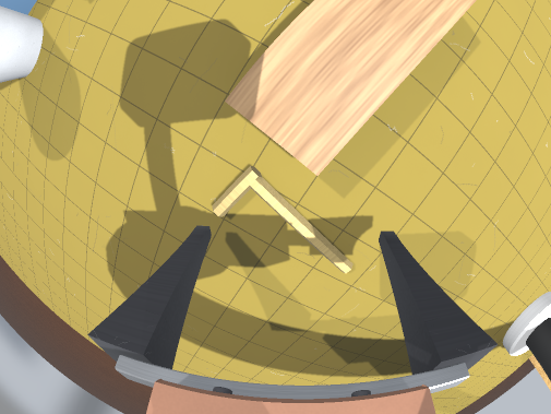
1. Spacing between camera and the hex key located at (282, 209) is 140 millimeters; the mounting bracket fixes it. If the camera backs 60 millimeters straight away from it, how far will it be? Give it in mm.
That comes to 200 millimeters.
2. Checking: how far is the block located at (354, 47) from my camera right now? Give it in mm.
The distance between the lens and the block located at (354, 47) is 86 millimeters.
